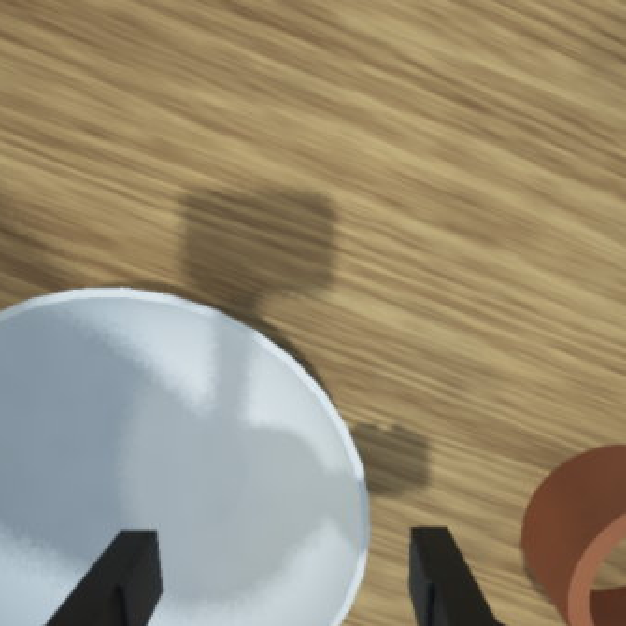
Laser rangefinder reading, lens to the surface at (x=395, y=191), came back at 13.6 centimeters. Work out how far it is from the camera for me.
The camera is separated from the surface at (x=395, y=191) by 13.6 centimeters.
